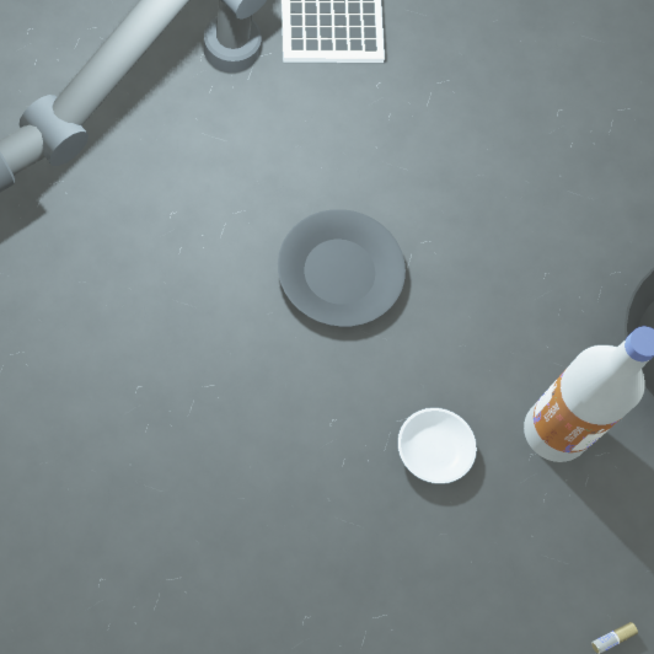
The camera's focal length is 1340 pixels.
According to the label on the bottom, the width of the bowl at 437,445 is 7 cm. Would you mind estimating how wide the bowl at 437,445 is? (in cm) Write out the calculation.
True span = 7.0 cm (given)
No estimate is needed, so the answer is 7.0 cm.
